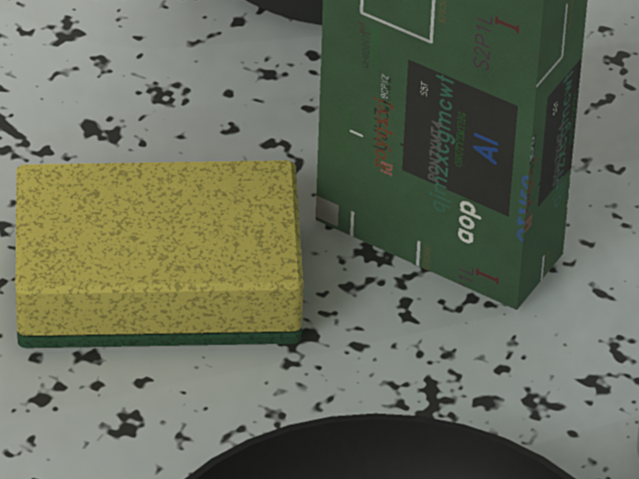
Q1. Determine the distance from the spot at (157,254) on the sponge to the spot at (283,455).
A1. About 0.12 m.

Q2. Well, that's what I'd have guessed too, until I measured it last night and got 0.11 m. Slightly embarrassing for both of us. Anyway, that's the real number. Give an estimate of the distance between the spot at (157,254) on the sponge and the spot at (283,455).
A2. 0.11 m.

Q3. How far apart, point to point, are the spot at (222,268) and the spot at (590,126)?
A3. About 0.18 m.

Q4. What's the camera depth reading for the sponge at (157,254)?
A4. About 1.45 m.

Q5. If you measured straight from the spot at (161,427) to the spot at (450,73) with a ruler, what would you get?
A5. About 0.16 m.

